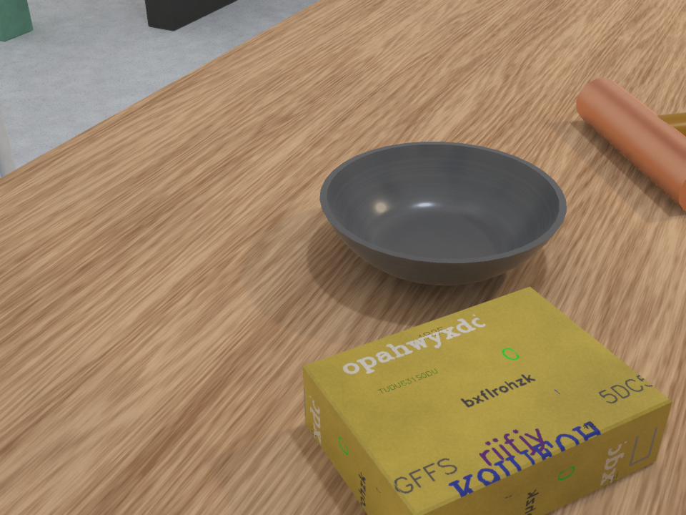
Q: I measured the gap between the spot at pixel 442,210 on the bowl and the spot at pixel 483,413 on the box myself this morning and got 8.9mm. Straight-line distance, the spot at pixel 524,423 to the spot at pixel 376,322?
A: Roughly 98mm
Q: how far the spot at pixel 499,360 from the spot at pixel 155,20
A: Roughly 2784mm
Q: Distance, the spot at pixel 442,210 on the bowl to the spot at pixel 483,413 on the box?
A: I think there's been a mix-up: it looks like 162mm, not 8.9mm.
